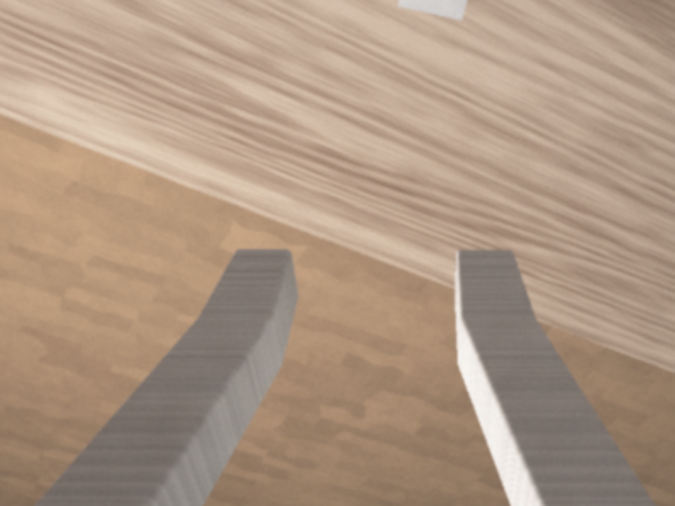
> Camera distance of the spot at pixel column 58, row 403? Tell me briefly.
Its depth is about 2.303 metres.
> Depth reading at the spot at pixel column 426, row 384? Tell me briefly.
2.01 metres.
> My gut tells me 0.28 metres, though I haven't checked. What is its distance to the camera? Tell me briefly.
Close to 2.01 metres.
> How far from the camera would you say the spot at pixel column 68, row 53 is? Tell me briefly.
Estimated at 0.449 metres.
